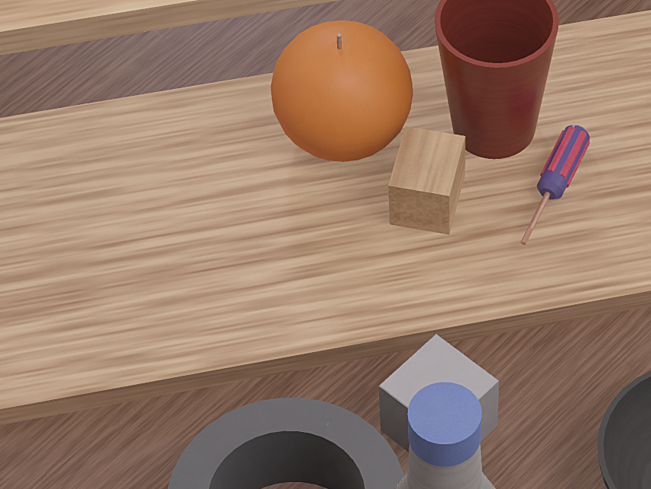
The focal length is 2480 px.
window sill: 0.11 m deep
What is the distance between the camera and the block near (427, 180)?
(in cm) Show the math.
Physical size ≈ 4.0 cm
Opposite edges: (391, 174), (462, 186)
Size in pixels = √((462 − 391)² + (186 − 174)²) = 72 px
Distance from the camera = focal length × physical size ÷ size in pixels = 2480 × 4.0 ÷ 72 = 137.8 cm
